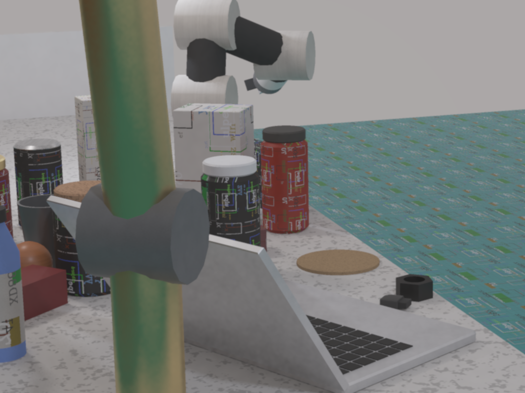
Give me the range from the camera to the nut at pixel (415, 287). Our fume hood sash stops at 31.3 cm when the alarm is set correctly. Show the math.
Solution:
True size ≈ 4.2 cm
Edge pixels: (396, 288), (432, 288)
Apparent size = 432 - 396 = 36 px
Focal length ≈ 1280 px
Distance from the camera = focal length · true size / apparent size = 1280 · 4.2 / 36 = 149.3 cm
